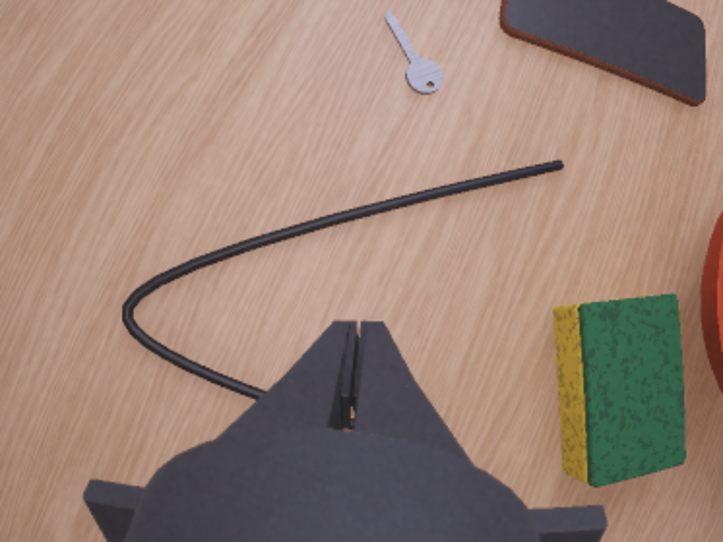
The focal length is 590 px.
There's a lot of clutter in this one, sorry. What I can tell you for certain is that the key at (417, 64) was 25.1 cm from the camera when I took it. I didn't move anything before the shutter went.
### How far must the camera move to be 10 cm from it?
15.1 cm.

